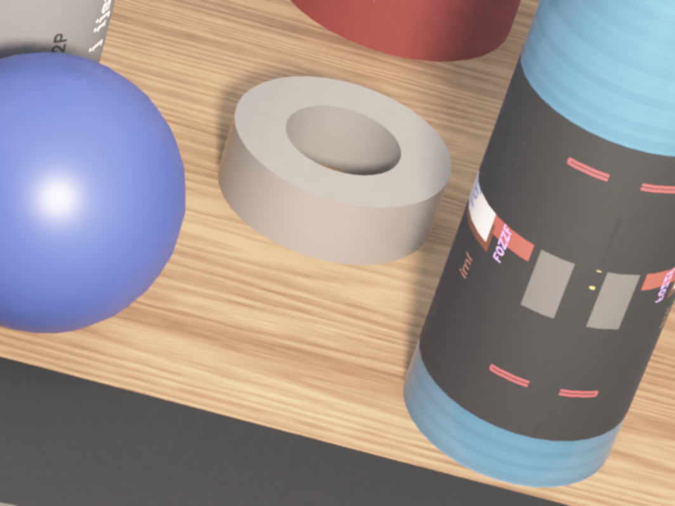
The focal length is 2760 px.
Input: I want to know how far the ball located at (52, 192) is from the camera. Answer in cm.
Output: 62 cm
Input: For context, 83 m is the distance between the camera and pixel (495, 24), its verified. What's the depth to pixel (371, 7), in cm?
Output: 81 cm
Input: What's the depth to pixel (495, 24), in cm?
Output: That 83 m doesn't fit this picture. I'd estimate 83 cm.
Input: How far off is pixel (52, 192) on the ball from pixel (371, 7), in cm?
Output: 21 cm
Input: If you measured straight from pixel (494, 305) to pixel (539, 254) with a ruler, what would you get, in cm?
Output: 2 cm
